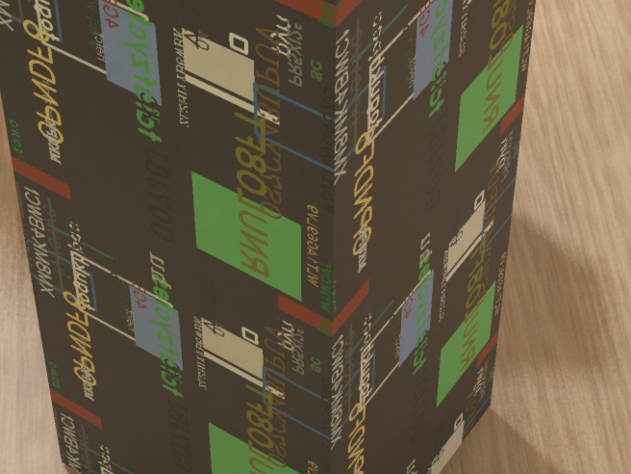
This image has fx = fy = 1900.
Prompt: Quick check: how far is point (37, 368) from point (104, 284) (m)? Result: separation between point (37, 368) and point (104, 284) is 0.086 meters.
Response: 0.086

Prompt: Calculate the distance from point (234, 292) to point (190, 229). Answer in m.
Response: 0.014

